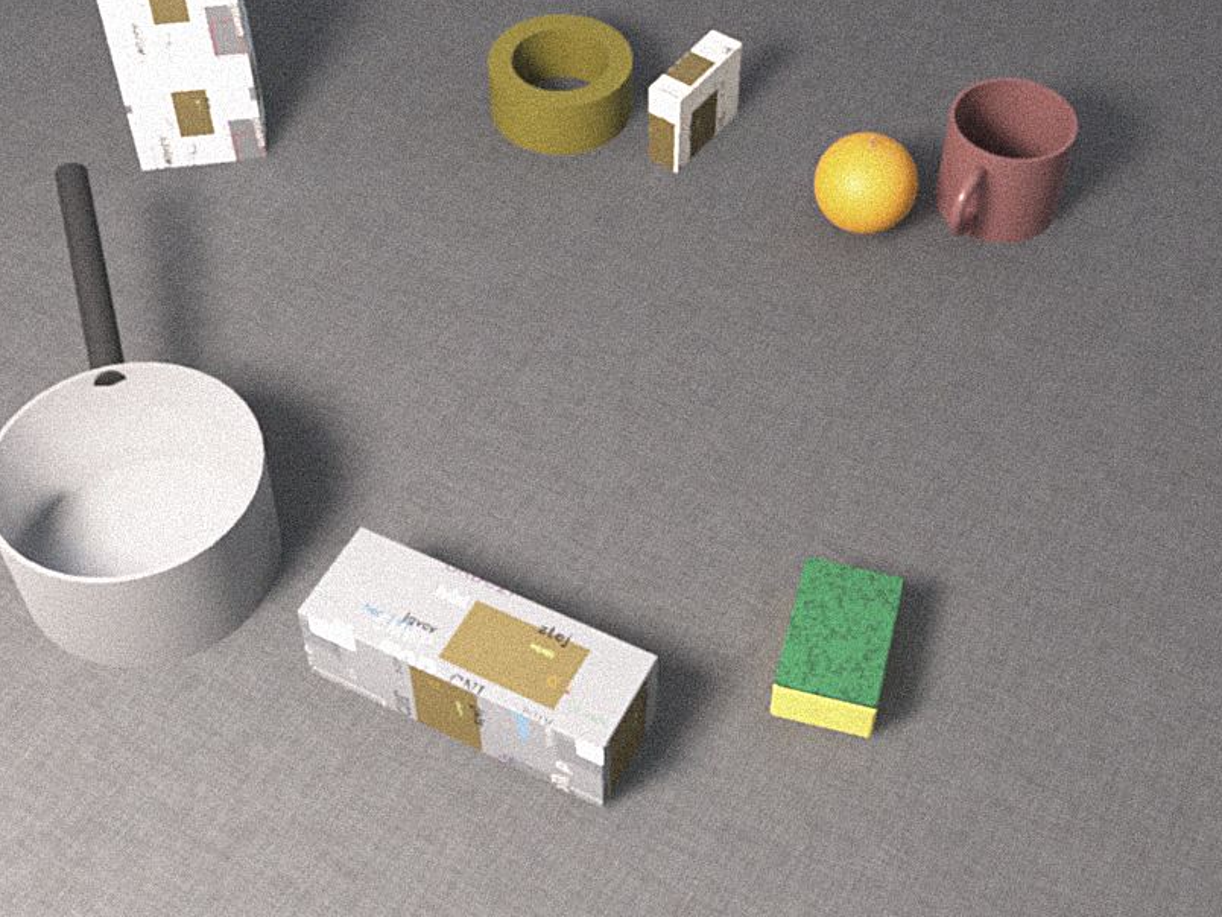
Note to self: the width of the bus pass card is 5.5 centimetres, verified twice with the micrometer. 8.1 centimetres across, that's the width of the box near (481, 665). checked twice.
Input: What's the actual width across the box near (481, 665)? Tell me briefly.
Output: The answer is 8.1 centimetres.
